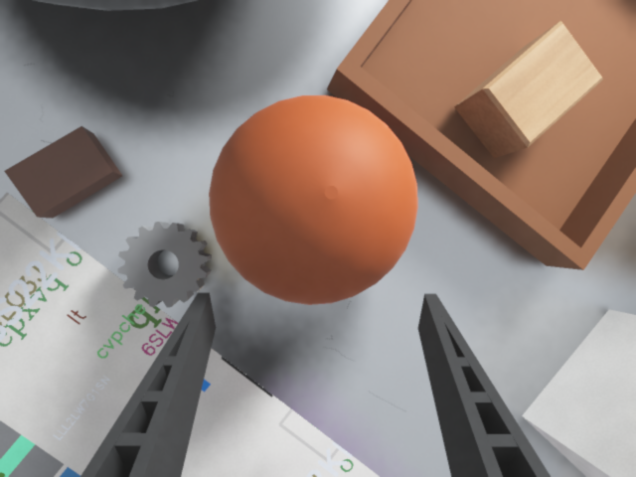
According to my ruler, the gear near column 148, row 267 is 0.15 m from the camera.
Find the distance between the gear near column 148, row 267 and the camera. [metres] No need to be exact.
No need to estimate: it's 0.15 m.
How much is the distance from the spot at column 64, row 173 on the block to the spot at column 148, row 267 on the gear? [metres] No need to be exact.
Straight line: 0.04 m.
